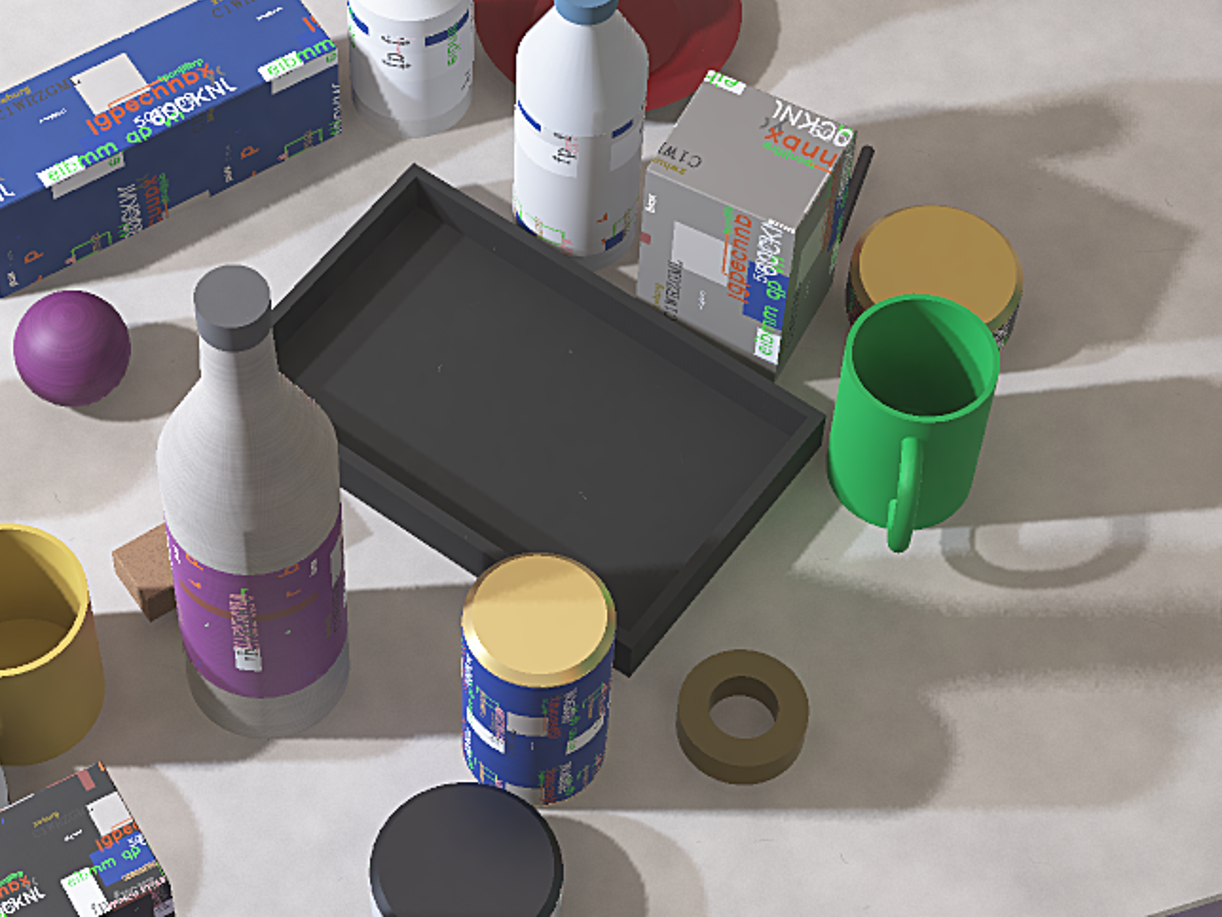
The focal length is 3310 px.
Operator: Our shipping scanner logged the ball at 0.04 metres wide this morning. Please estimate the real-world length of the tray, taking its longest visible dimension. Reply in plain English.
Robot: 0.18 metres end to end.
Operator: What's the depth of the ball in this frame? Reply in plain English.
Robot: That's 1.14 metres.
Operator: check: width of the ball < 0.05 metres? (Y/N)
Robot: Y
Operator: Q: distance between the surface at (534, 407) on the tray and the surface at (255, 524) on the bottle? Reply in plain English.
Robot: 0.21 metres
